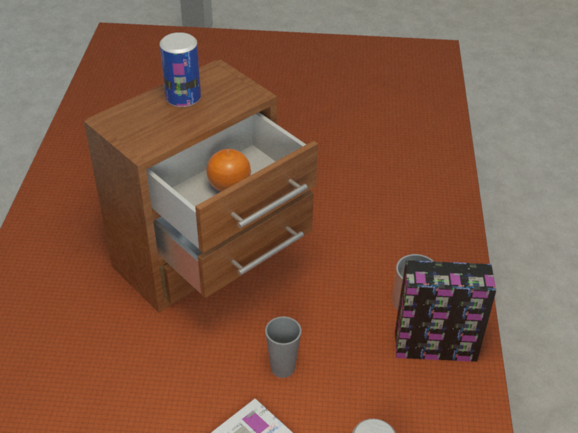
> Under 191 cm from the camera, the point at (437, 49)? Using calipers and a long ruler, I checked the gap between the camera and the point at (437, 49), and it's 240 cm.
No.
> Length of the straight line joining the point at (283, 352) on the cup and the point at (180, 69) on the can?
Straight-line distance, the point at (283, 352) on the cup to the point at (180, 69) on the can: 54 cm.
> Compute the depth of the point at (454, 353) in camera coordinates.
The range from the camera to the point at (454, 353) is 157 cm.
